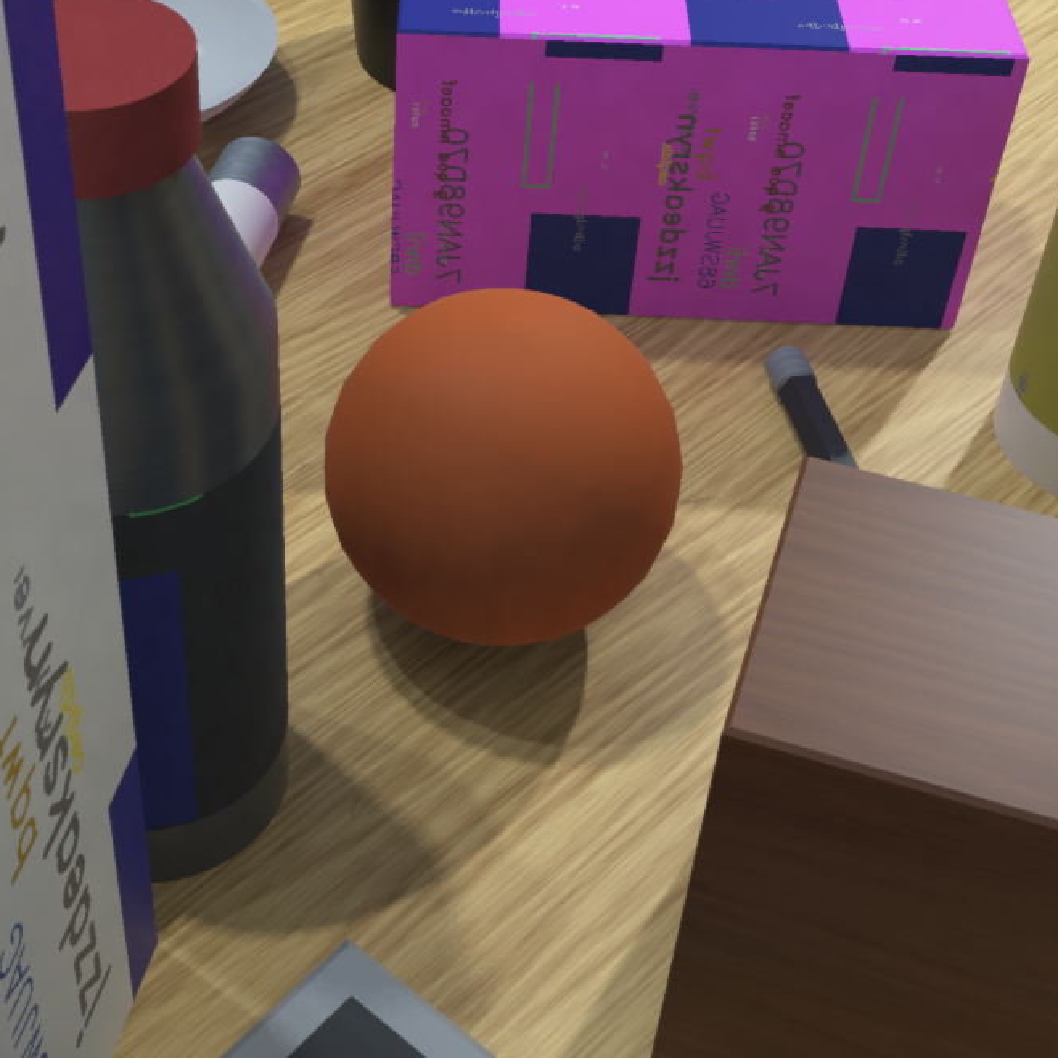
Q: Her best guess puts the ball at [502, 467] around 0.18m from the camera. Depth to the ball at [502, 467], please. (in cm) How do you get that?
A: Physical size: about 6.4 cm
Edge pixels: (325, 467), (682, 467)
Apparent size = 682 - 325 = 357 px
Focal length: about 1880 px
Distance from the camera = focal length * physical size / apparent size = 1880 * 6.4 / 357 = 33.7 cm
